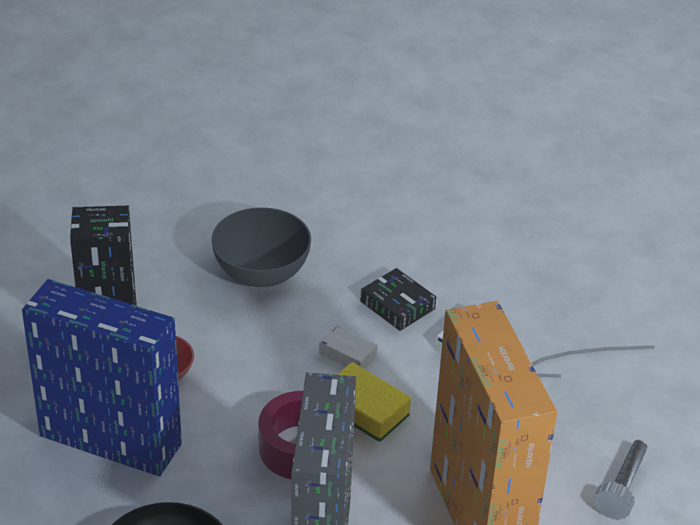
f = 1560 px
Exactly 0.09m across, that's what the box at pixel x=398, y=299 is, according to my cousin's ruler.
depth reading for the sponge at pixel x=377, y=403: 2.11m
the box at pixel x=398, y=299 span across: 0.09m
